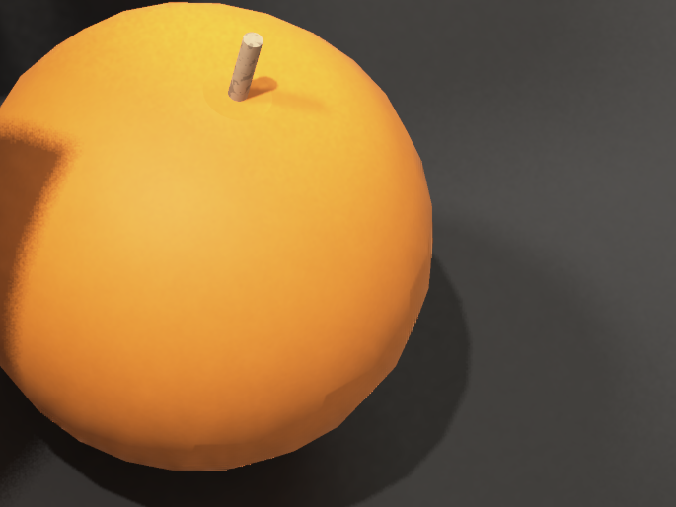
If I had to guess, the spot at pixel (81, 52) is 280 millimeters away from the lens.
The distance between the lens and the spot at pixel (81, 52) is 442 millimeters.
